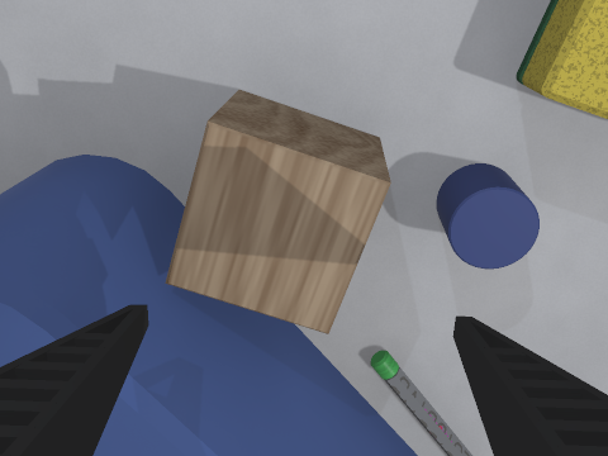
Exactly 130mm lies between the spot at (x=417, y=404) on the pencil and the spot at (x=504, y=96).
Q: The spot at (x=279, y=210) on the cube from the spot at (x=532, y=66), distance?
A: 94mm
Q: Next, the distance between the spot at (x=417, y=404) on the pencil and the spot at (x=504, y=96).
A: 130mm
